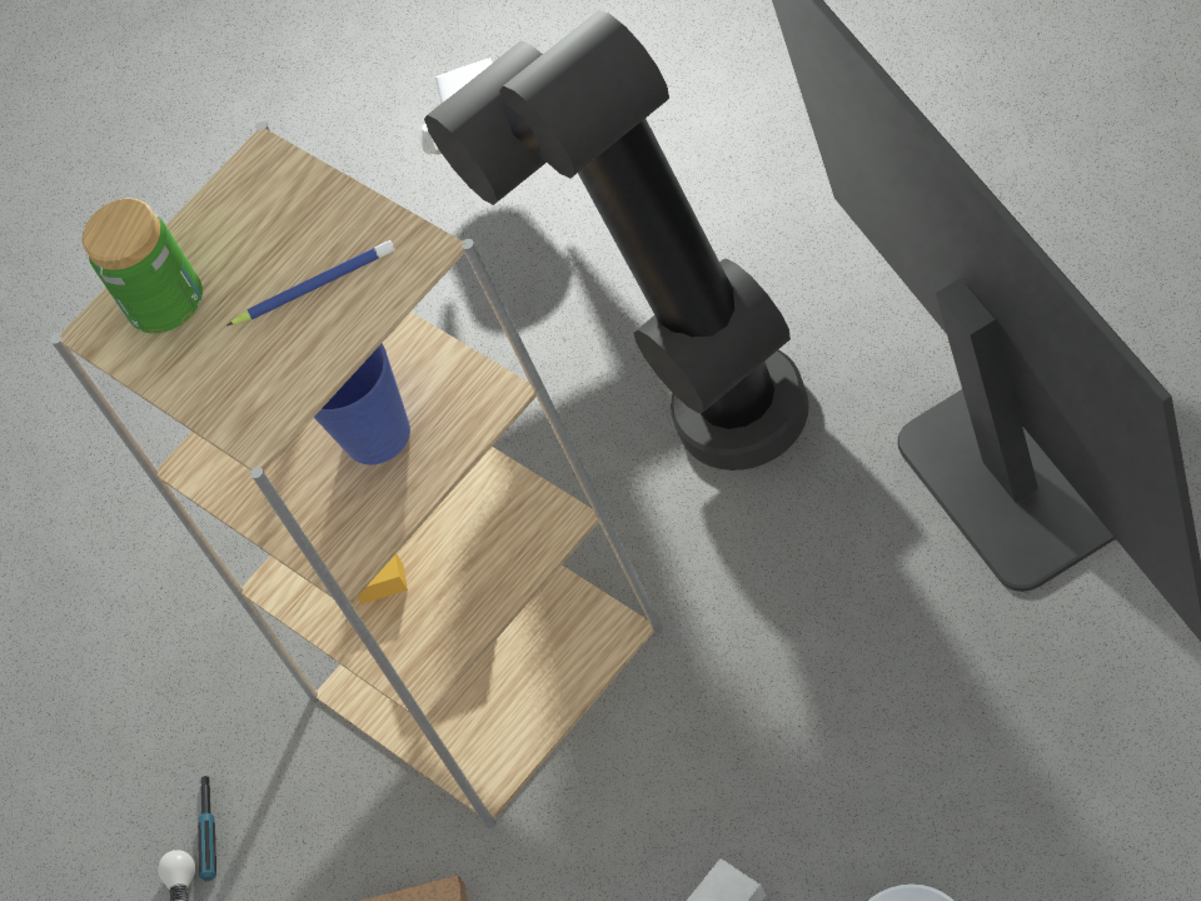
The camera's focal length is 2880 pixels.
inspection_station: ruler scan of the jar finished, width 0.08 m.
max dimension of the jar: 0.14 m
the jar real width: 0.08 m
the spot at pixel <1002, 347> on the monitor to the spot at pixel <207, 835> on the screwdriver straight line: 1.11 m
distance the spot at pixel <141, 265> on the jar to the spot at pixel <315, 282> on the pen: 0.17 m
